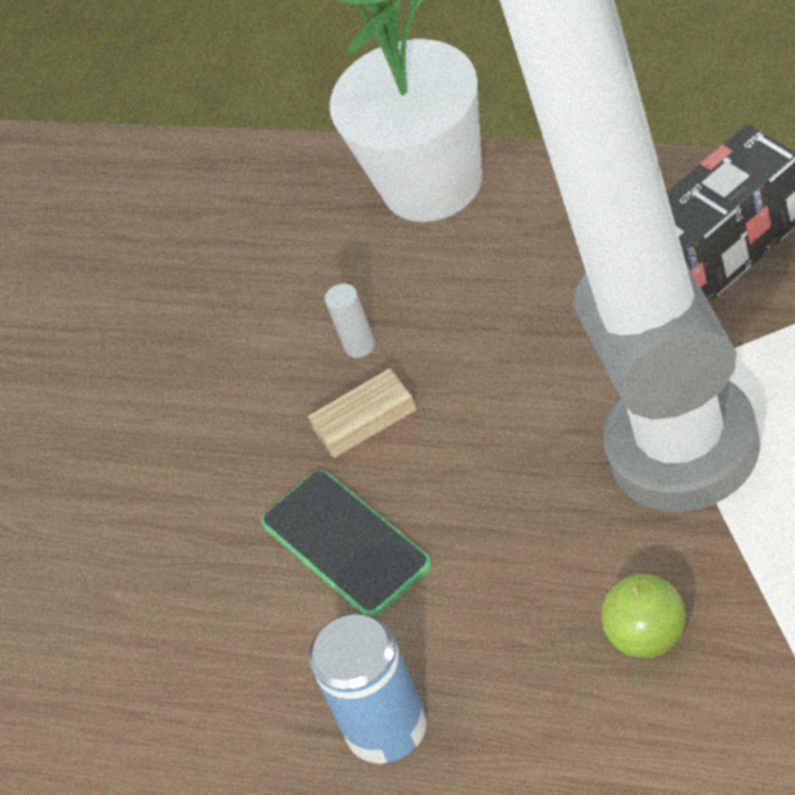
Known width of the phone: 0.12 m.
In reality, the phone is 0.12 m wide.
